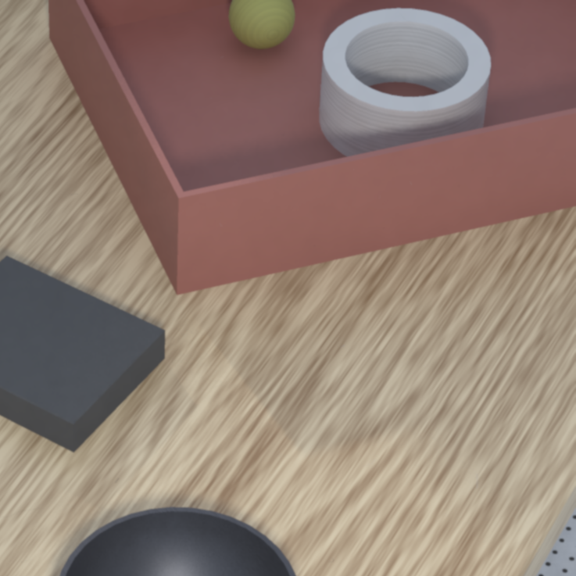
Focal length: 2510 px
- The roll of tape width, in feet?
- roughly 0.3 feet
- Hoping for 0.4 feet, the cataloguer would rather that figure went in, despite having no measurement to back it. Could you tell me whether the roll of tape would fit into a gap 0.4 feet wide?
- yes
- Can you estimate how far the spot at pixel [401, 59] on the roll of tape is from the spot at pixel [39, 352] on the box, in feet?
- 1.1 feet
